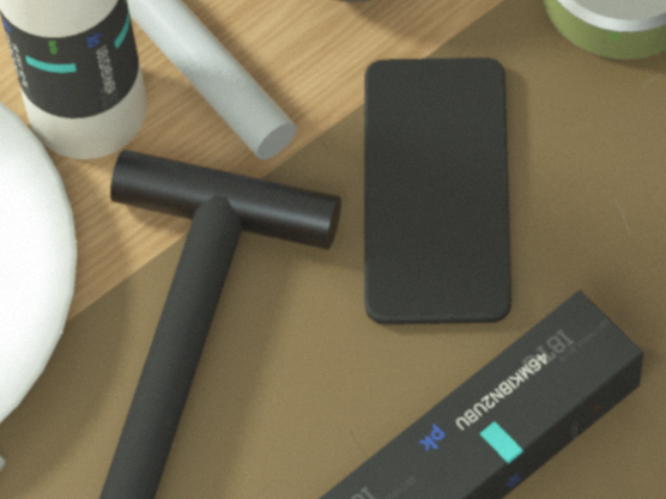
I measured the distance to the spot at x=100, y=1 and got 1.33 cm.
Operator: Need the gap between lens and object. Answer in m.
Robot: About 1.33 metres, going by the photo. Is 1.33 cm a typo?
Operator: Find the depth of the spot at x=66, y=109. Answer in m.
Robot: 1.4 metres
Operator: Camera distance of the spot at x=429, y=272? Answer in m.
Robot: 1.4 metres
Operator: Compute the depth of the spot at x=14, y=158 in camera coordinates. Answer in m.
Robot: 1.43 metres
